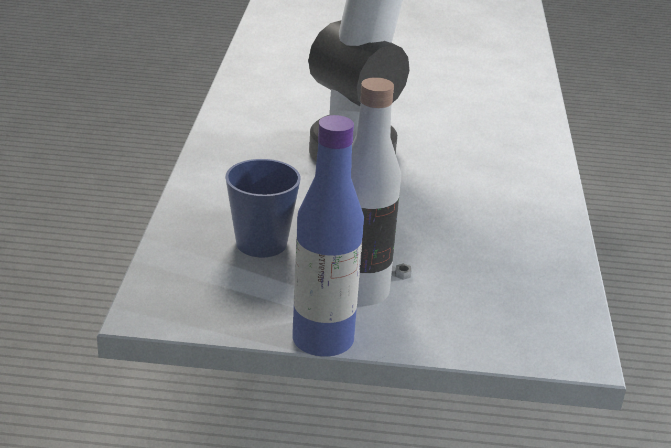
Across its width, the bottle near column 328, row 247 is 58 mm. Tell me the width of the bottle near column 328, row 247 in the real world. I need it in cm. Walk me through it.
True size = 5.8 cm (your figure)
No estimate is needed, so the answer is 5.8 cm.
